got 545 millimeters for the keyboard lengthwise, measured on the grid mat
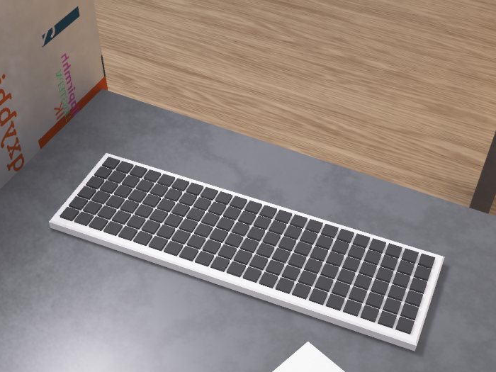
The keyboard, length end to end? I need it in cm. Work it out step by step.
Real span ≈ 54.5 cm (as stated)
There's nothing to calculate: the length is 54.5 cm.
